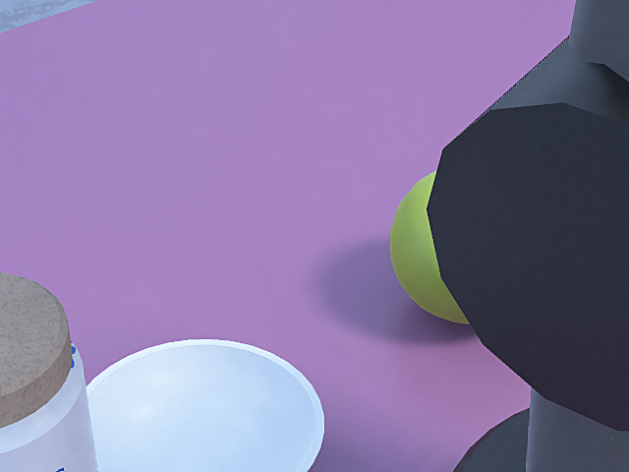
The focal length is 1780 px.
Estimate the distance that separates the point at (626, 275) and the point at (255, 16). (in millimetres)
Approximately 473 mm.

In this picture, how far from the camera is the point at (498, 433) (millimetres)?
Approximately 613 mm.

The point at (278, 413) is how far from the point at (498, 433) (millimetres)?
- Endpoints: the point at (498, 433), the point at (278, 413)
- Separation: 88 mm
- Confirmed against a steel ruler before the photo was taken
88 mm.

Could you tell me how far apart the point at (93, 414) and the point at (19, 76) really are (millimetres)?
Approximately 257 mm.

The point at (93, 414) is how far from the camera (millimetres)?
Approximately 646 mm.

